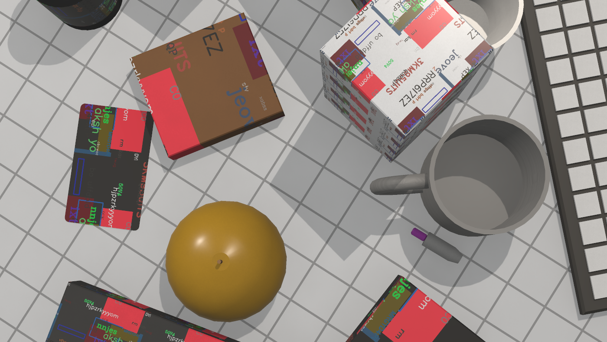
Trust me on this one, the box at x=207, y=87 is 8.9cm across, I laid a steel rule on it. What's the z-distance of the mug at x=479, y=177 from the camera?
86.6cm
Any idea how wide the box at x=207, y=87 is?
8.9cm
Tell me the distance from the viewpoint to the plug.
85.6cm
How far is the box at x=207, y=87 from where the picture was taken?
85.1cm
